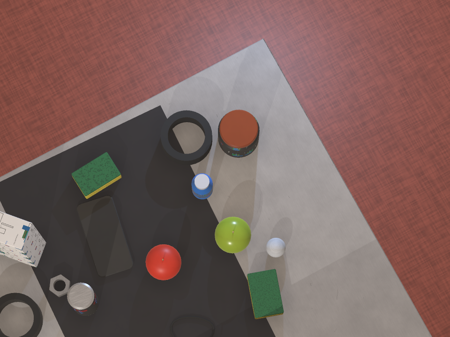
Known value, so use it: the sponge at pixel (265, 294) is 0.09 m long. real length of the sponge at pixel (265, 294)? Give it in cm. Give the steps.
Real size = 9.0 cm, as given
So the length is 9.0 cm.
